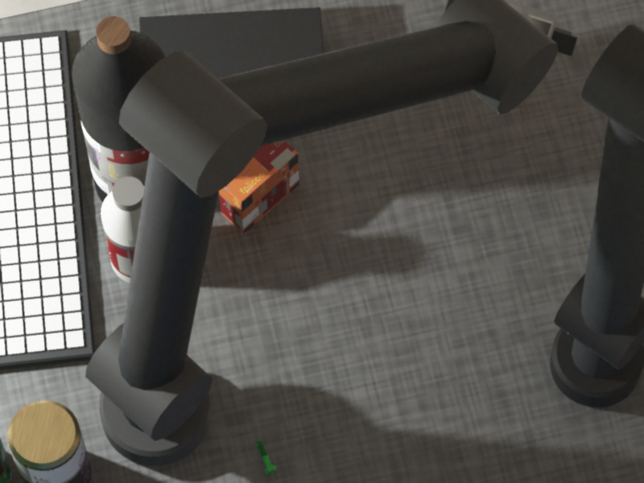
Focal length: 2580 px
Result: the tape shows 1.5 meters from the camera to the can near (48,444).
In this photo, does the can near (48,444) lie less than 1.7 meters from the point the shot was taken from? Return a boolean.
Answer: true
